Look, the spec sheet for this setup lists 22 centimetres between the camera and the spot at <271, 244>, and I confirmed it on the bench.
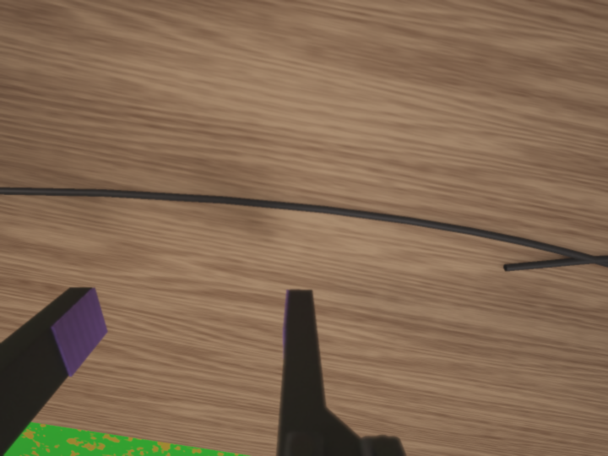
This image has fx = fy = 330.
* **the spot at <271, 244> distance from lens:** 22 centimetres
